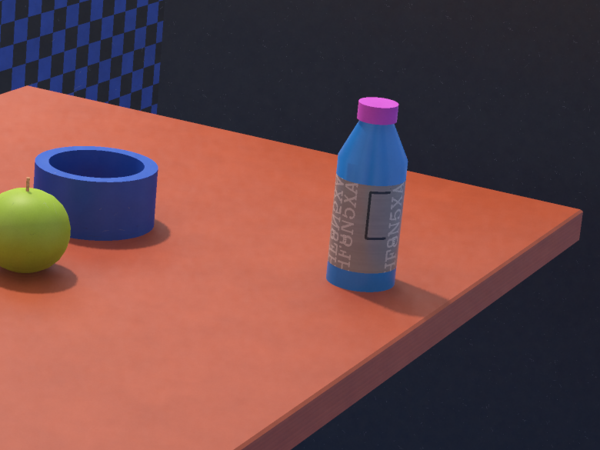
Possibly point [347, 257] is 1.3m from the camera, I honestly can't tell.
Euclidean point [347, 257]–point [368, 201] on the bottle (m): 0.05
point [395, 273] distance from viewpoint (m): 1.65
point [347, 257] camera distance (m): 1.63
